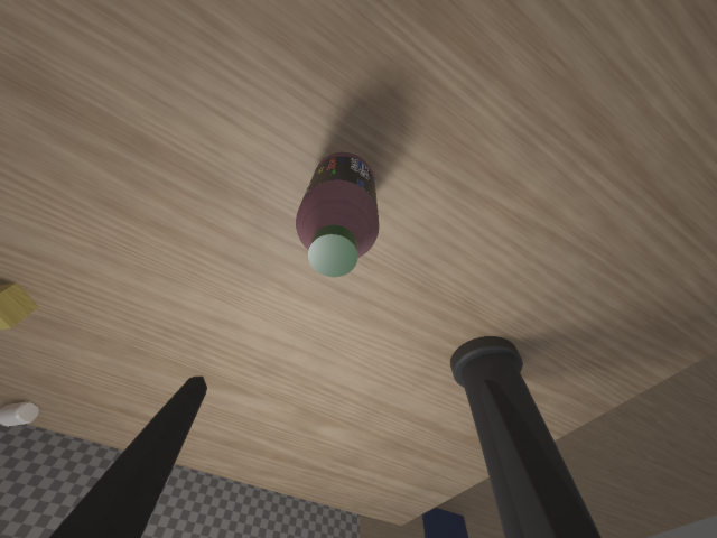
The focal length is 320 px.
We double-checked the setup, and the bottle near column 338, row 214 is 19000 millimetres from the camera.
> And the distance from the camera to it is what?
I think there's been a mix-up: it looks like 201 millimetres, not 19000 millimetres.
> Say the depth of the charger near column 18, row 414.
478 millimetres
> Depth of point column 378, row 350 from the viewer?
428 millimetres
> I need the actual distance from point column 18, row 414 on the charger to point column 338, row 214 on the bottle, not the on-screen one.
623 millimetres
